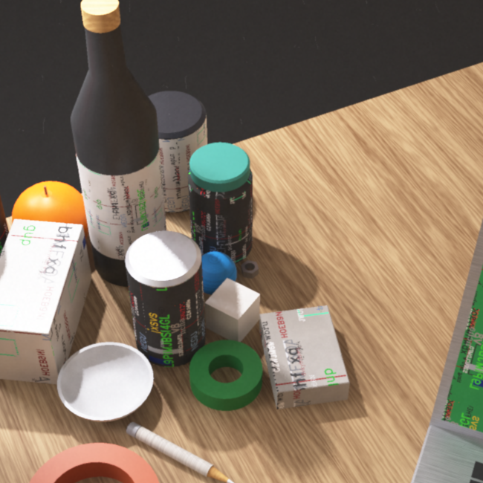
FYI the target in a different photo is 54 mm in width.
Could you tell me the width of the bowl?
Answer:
~85 mm
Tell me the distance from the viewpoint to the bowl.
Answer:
~945 mm
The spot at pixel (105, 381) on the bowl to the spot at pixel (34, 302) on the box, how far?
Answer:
~99 mm
